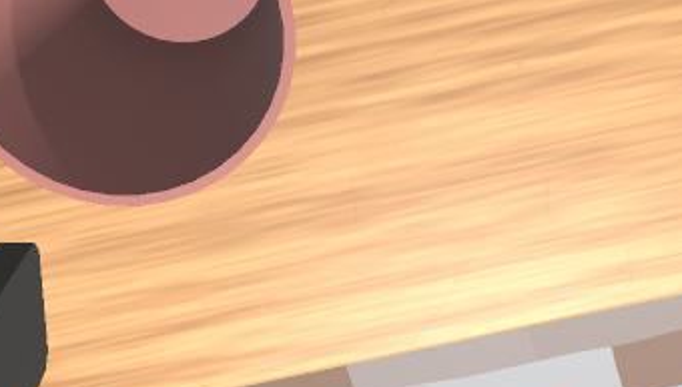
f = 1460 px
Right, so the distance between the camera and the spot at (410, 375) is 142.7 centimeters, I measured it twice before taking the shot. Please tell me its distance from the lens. It's 142.7 centimeters away.
